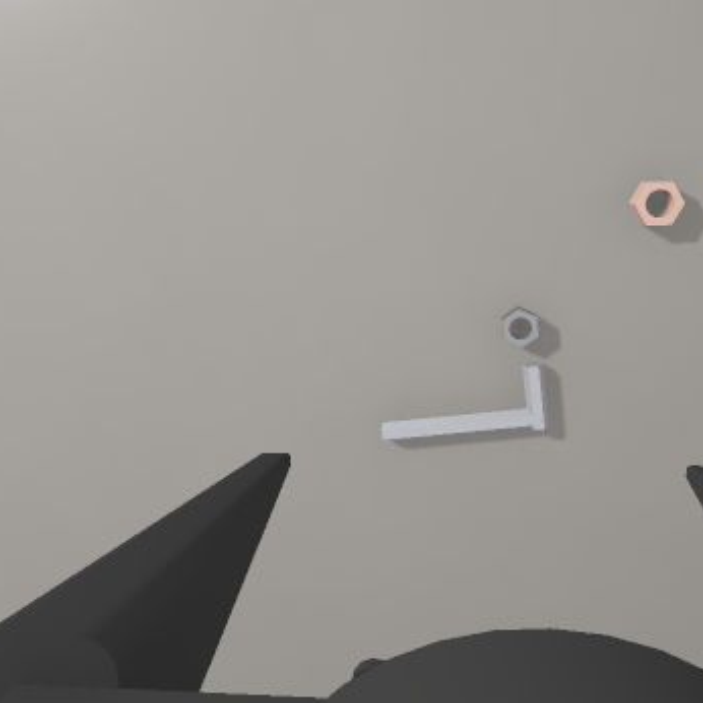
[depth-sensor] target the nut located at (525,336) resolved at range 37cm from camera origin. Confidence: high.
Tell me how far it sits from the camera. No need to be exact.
37cm
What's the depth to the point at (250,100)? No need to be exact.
36cm
